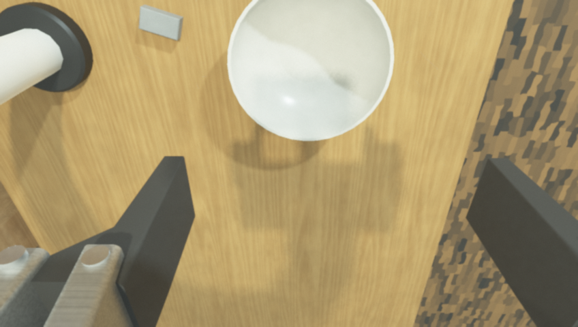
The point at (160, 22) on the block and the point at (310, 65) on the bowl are 15.8cm apart.
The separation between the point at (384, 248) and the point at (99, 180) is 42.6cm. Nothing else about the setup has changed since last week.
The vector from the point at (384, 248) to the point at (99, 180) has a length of 42.6cm.
